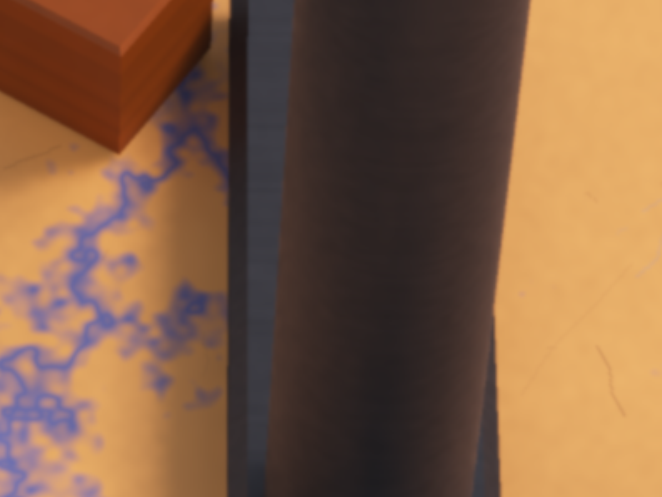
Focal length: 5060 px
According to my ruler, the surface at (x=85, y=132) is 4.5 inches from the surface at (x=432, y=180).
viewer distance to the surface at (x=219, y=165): 23.4 inches
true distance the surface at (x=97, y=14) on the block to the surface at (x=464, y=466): 3.2 inches
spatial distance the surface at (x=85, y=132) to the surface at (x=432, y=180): 4.5 inches
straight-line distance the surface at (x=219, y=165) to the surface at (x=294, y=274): 3.5 inches
